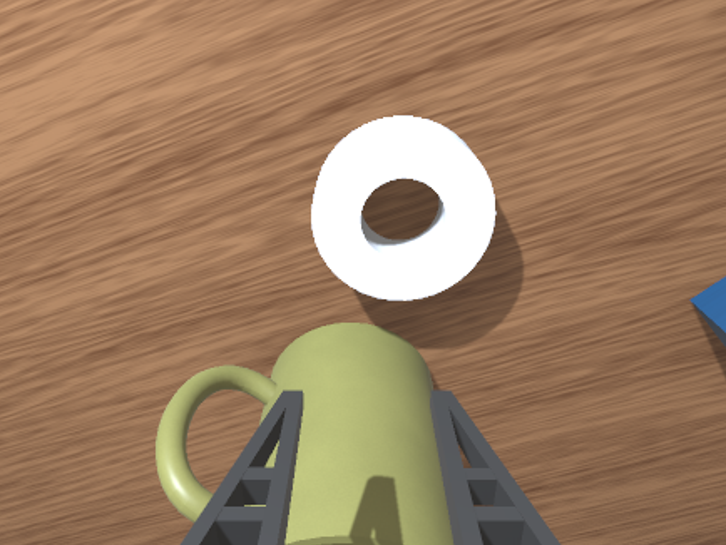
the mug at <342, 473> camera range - 168 millimetres.
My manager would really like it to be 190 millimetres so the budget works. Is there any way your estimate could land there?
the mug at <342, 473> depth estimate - 168 millimetres.
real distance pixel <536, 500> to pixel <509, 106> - 212 millimetres.
